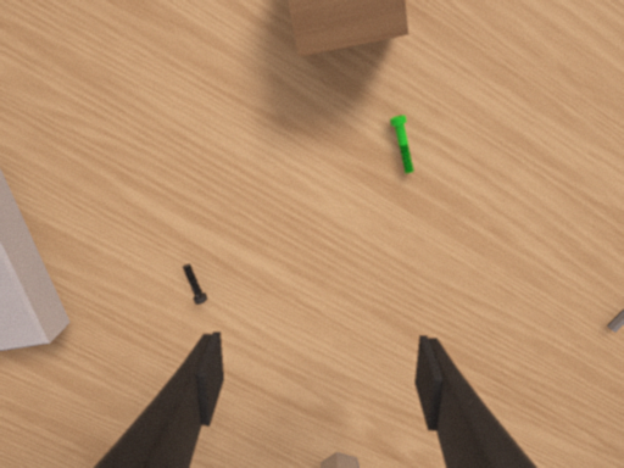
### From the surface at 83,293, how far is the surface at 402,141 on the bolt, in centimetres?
15.4 cm

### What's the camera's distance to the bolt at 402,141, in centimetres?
17.3 cm

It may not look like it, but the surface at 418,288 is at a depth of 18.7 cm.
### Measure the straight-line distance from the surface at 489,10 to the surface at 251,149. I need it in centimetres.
9.1 cm

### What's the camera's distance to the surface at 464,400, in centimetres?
8.9 cm

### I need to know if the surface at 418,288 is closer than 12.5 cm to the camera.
no

